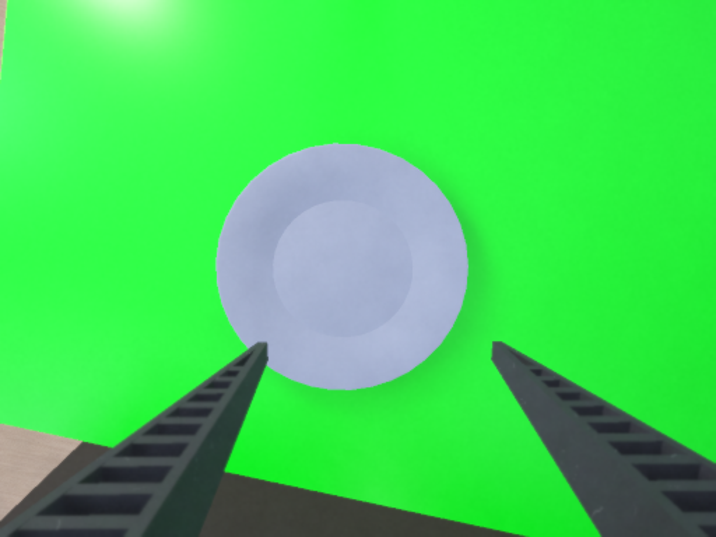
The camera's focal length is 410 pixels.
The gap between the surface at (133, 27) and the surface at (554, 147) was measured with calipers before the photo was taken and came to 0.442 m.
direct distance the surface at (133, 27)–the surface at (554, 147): 0.442 m.
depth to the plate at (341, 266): 0.445 m.
